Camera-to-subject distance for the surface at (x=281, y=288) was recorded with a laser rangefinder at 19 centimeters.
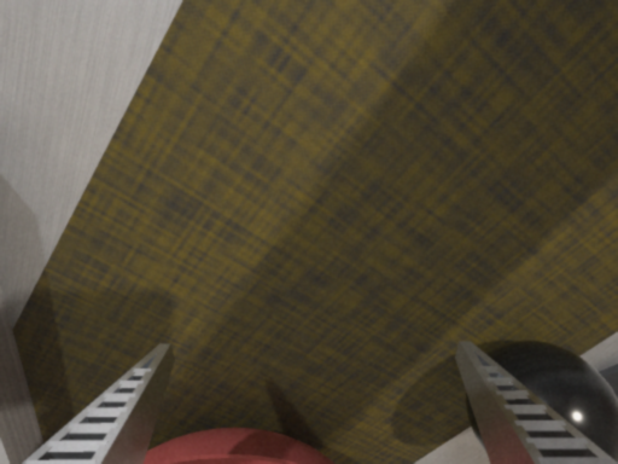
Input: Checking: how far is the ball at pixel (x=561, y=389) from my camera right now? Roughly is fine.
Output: Roughly 17 centimeters.
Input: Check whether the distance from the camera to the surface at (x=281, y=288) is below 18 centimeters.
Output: No.
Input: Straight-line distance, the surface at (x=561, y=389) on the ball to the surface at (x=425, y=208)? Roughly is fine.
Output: Roughly 10 centimeters.
